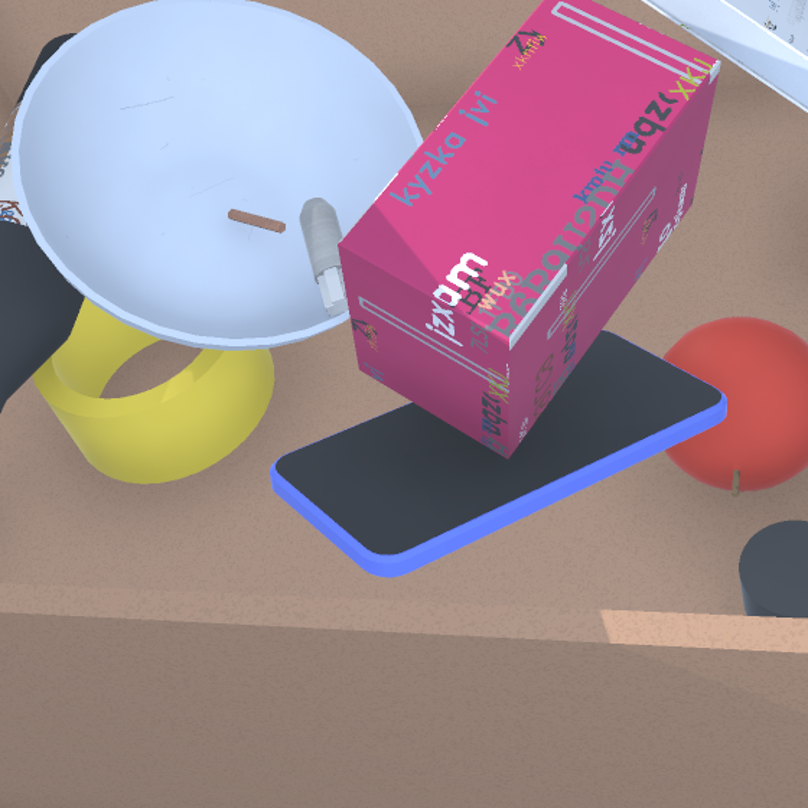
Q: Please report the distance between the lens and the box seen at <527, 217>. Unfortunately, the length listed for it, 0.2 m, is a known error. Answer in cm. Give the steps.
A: Real size ≈ 14.2 cm
Opposite edges: (395, 390), (654, 31)
Size in the image = √((654 - 395)² + (390 - 31)²) = 443 px
Focal length ≈ 1460 px
Depth = focal length × real size / size in the image = 1460 × 14.2 / 443 = 46.8 cm
